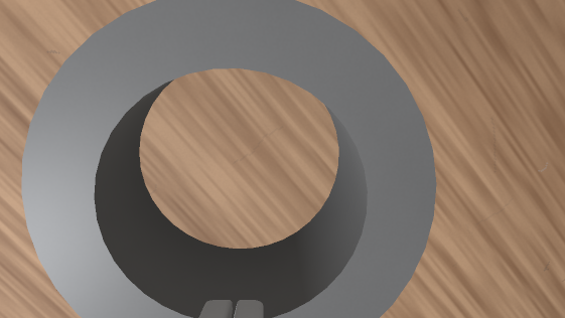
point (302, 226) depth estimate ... 7.2 in
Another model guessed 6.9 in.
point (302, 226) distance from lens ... 7.2 in
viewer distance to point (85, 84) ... 4.5 in
